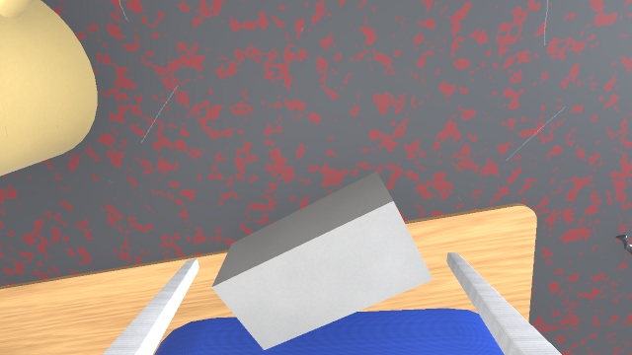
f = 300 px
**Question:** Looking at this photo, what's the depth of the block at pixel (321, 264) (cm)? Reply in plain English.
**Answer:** Estimated at 10.8 centimeters.

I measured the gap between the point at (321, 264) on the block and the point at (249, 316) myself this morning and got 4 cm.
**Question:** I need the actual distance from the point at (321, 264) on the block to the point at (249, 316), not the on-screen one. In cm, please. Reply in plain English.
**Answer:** I'll go with the given 4 centimeters.

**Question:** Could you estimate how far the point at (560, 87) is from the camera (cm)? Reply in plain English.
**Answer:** The depth is 12.8 centimeters.

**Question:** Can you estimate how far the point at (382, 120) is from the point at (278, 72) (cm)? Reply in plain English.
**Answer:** It comes to 4.9 centimeters.

